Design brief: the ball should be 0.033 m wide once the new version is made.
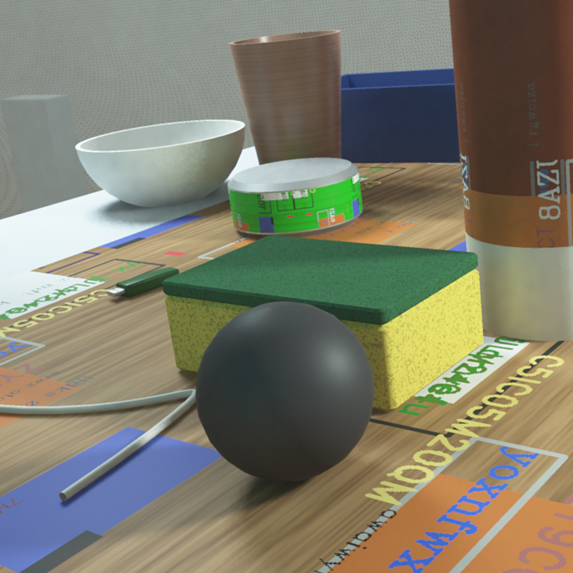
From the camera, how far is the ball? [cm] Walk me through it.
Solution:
Real size ≈ 5.4 cm
Opposite edges: (202, 424), (367, 358)
Size in the image = √((367 − 202)² + (424 − 358)²) = 178 px
Focal length ≈ 980 px
Depth = focal length × real size ÷ size in the image = 980 × 5.4 ÷ 178 = 29.7 cm
